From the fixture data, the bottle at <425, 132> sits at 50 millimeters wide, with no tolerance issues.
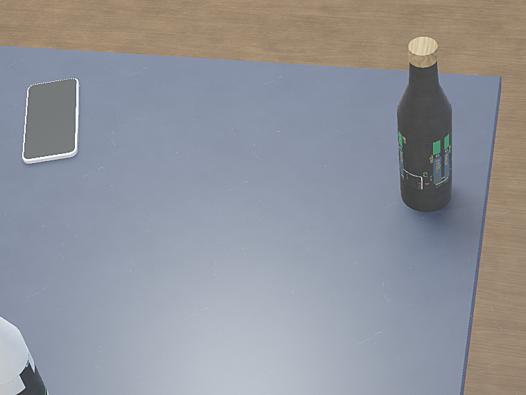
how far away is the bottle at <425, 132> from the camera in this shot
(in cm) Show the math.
True size = 5.0 cm, as given
Endpoints: (397, 124), (452, 124)
Apparent size = 452 - 397 = 55 px
Focal length ≈ 1100 px
Depth = focal length * true size / apparent size = 1100 * 5.0 / 55 = 100.0 cm
